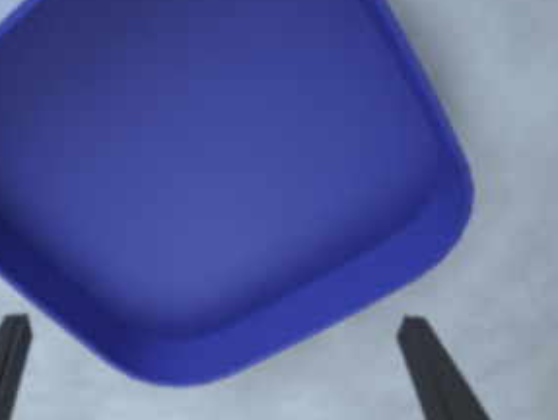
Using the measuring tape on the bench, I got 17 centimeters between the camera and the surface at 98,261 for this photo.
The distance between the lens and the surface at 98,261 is 17 centimeters.
